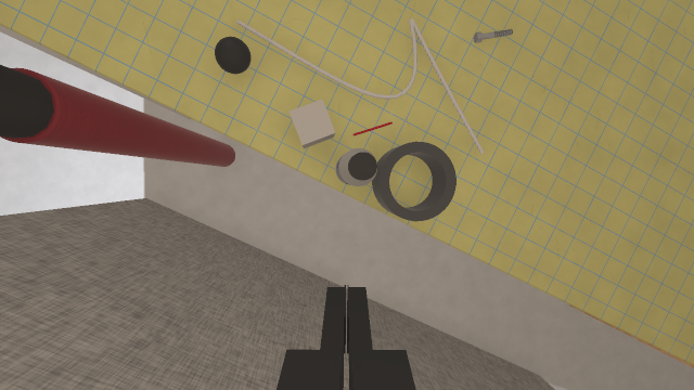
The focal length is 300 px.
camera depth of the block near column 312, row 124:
37.8 centimetres
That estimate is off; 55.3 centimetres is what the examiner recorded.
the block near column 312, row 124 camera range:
55.3 centimetres
